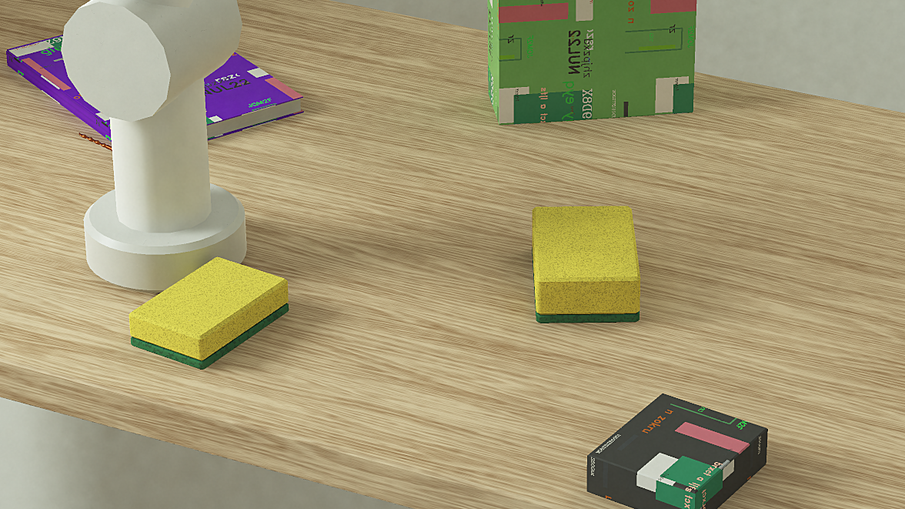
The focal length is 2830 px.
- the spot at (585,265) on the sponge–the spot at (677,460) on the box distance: 0.23 m
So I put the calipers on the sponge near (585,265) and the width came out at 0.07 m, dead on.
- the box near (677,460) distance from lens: 1.67 m
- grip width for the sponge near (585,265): 0.07 m
